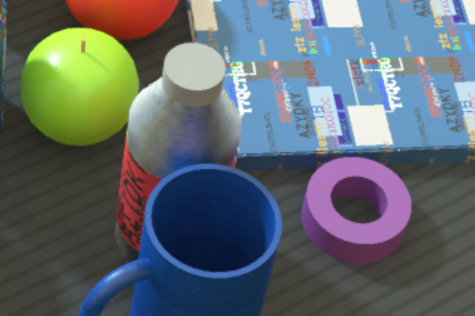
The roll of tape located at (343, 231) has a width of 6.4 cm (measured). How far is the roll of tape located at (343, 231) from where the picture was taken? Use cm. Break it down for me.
Real size = 6.4 cm (your figure)
Edge pixels: (305, 196), (407, 224)
Size in the image = √((407 - 305)² + (224 - 196)²) = 106 px
Focal length ≈ 1650 px
Depth = focal length · real size / size in the image = 1650 · 6.4 / 106 = 99.6 cm
